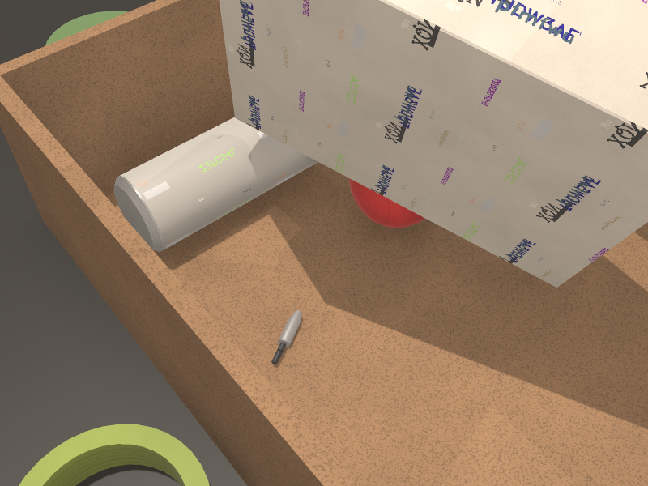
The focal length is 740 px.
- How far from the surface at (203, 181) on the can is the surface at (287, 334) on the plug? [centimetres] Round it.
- ~11 cm
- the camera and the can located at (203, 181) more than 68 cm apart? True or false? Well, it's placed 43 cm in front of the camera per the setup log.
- false
